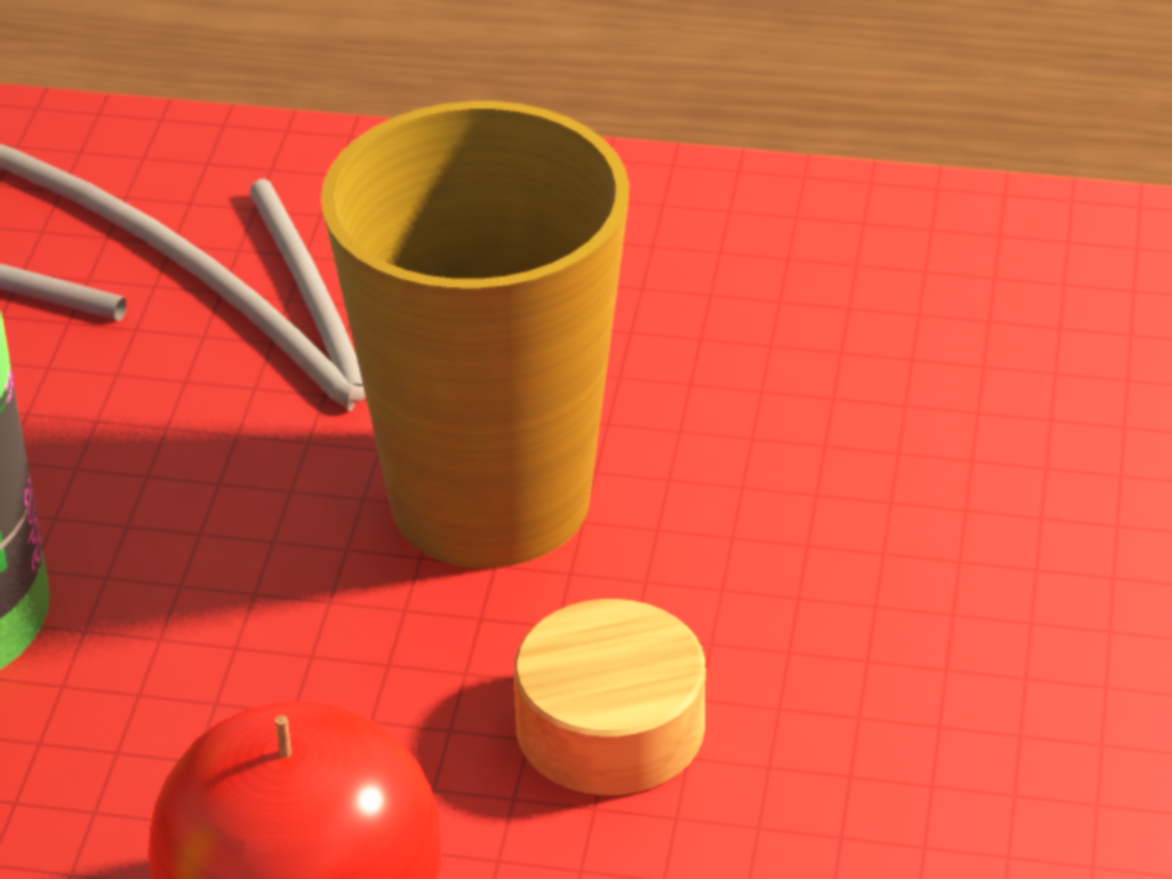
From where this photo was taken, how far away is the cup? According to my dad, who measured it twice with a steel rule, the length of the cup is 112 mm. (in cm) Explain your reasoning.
Actual size = 11.2 cm (from the question)
Edge pixels: (454, 102), (555, 548)
Apparent size = sqrt((555 - 454)^2 + (548 - 102)^2) = 457 px
Focal length: about 3240 px
Depth = focal length * actual size / apparent size = 3240 * 11.2 / 457 = 79.4 cm
